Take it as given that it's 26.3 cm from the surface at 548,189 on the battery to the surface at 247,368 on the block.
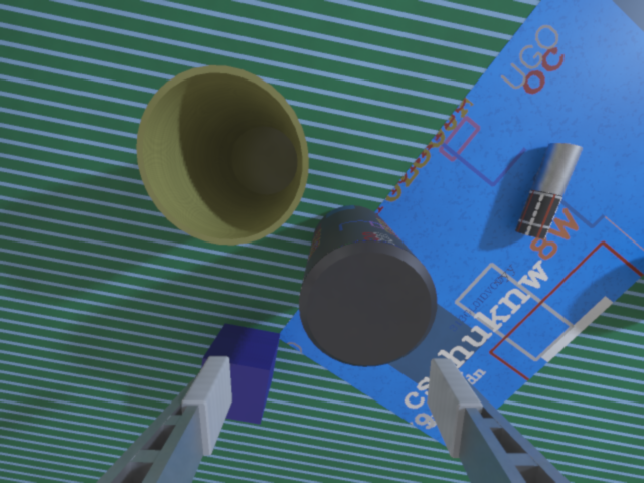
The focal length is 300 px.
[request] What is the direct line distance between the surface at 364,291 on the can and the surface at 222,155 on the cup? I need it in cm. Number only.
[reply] 15.3
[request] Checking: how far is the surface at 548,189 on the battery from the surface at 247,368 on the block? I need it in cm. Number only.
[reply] 26.3
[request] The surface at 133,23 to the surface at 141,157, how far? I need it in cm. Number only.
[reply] 14.9
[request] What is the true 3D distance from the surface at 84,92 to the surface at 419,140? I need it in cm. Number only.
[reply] 26.1
